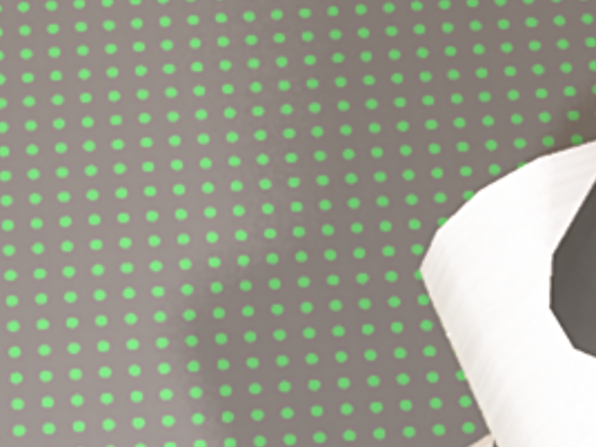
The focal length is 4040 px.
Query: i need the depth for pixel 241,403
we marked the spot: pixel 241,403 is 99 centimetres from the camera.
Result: 99 centimetres
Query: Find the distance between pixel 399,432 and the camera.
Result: 98.7 centimetres
